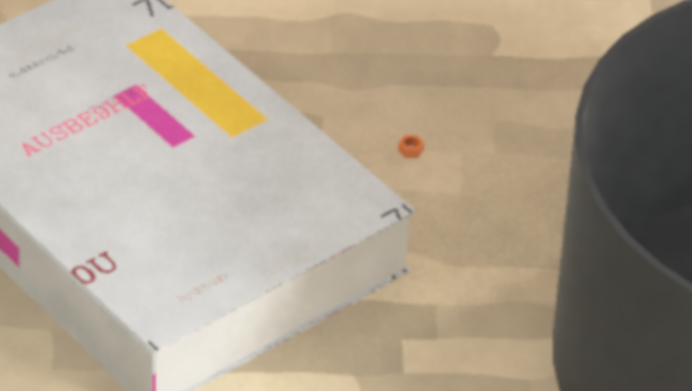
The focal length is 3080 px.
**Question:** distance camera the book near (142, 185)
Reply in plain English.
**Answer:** The camera is separated from the book near (142, 185) by 1.24 m.

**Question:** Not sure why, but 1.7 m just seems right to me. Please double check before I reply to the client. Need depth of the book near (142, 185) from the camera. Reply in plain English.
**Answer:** The z-distance from the camera to the book near (142, 185) is 1.24 m.

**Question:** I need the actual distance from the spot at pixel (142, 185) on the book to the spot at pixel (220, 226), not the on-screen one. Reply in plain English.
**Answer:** Taking depth into account, the spot at pixel (142, 185) on the book and the spot at pixel (220, 226) are 0.04 m apart.

